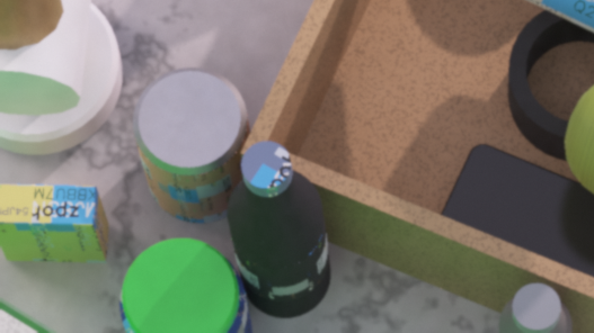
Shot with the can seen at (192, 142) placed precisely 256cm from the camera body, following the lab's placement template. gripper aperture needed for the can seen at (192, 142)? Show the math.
Distance from the camera = 256.0 cm, as given
Edges: (141, 160), (250, 130)
Size in pixels = sqrt((250 - 141)^2 + (160 - 130)^2) = 113 px
Focal length ≈ 3390 px
Real size = distance from the camera * size in pixels / focal length = 256.0 * 113 / 3390 = 8.5 cm
